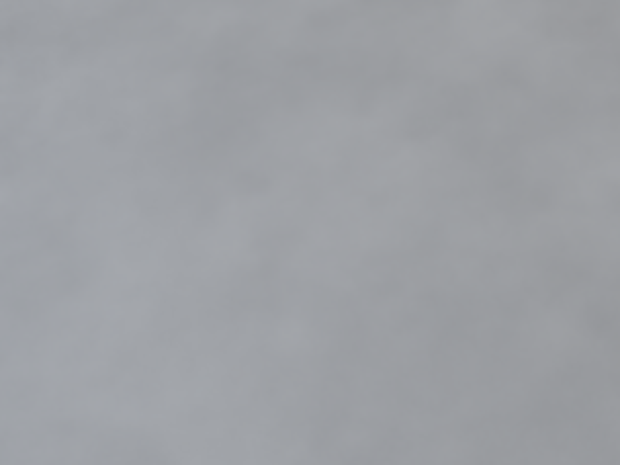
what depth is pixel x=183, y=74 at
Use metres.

0.344 m

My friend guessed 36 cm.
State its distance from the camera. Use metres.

0.344 m

